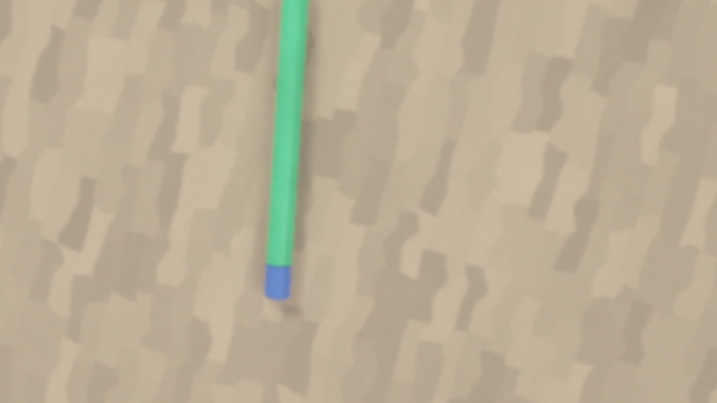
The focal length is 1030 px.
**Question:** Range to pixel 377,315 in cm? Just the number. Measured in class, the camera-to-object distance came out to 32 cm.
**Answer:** 32

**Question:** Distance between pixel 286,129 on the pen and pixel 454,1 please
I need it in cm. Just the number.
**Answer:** 6

